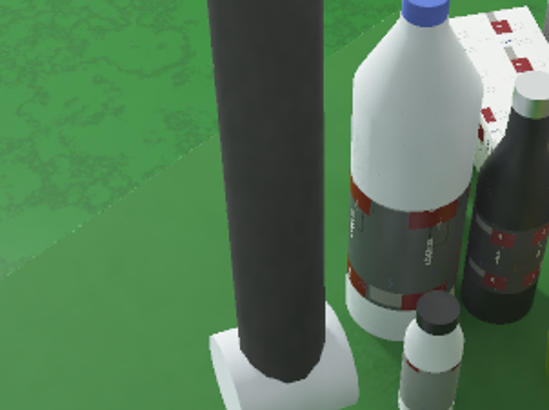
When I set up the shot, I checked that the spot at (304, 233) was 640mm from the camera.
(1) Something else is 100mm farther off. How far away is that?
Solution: 740mm
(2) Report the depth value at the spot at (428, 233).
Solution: 853mm
